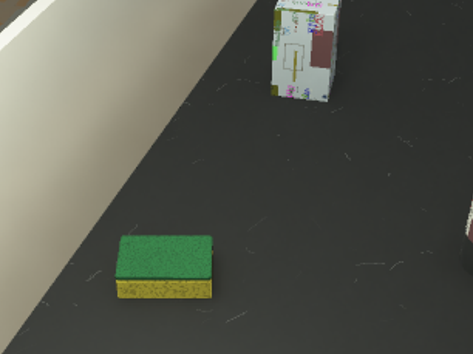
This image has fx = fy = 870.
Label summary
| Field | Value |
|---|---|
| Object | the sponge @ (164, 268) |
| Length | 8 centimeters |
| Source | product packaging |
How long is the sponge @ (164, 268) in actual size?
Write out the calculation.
Actual span ≈ 8.0 cm (as stated)
There's nothing to calculate: the length is 8.0 cm.
